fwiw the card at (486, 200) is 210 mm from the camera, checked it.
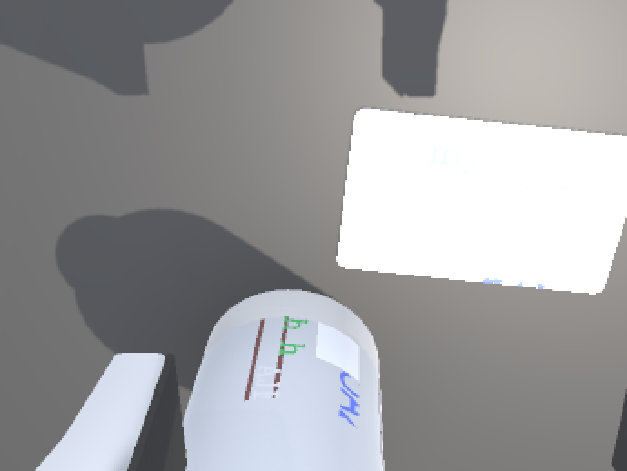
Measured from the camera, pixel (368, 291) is 229 mm away.
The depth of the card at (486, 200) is 210 mm.
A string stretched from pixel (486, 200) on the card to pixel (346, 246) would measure 46 mm.
